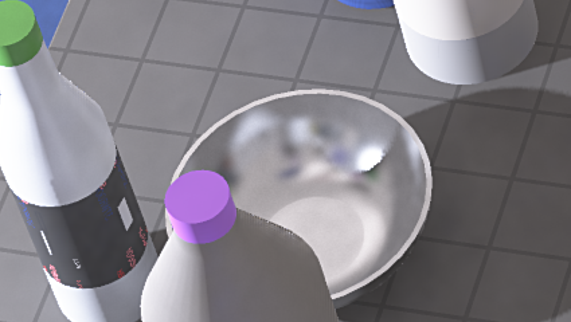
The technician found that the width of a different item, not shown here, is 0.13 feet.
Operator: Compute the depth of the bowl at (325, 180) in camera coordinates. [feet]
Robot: 7
